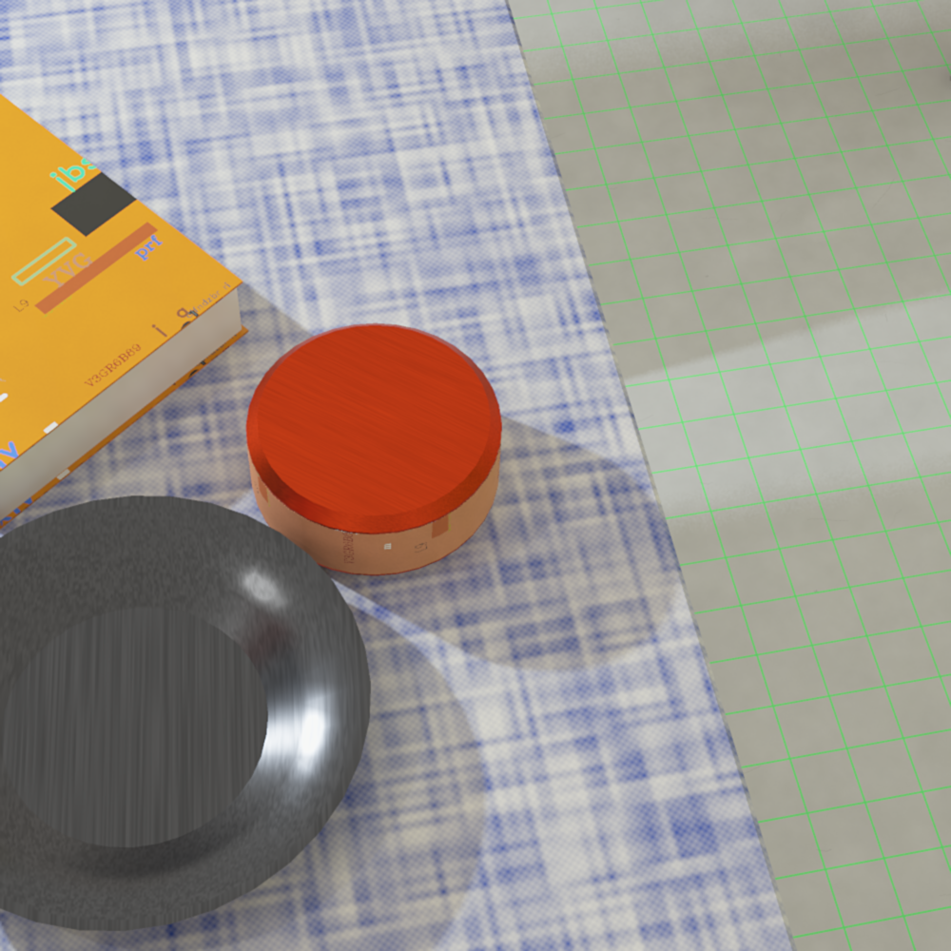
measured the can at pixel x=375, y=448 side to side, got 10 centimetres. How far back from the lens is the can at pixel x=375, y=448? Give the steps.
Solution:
Physical size ~ 10.0 cm (given)
Opposite edges: (247, 449), (500, 449)
Size in the image = 500 - 247 = 253 px
Focal length ~ 1960 px
Depth = focal length * physical size / size in the image = 1960 * 10.0 / 253 = 77.5 cm
